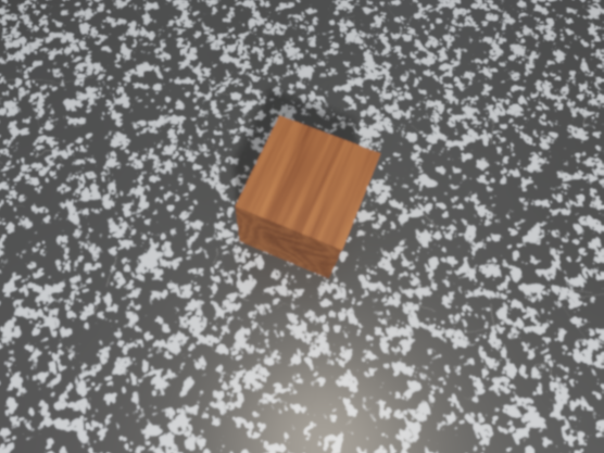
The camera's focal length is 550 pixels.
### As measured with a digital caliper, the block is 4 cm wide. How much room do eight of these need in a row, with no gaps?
That comes to 32 cm.

